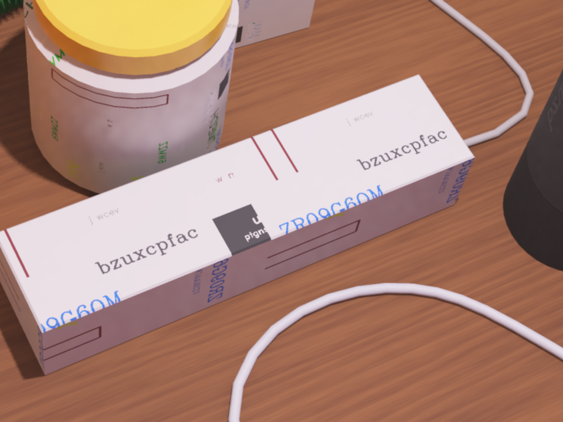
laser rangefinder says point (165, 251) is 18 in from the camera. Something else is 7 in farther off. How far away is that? 25 in
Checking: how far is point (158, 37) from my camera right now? 17.2 in
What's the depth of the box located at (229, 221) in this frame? 18.3 in
